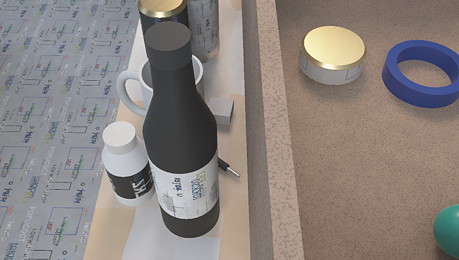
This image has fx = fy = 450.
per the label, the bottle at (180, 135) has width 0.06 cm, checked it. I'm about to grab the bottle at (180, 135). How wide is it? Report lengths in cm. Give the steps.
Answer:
0.06 cm can't be right, so I'll go by the picture.
Distance from the camera: about 35.7 cm
Edges: (142, 131), (216, 128)
Apparent size = sqrt((216 - 142)^2 + (131 - 128)^2) = 74 px
True size = distance from the camera * apparent size / focal length = 35.7 * 74 / 450 = 5.9 cm
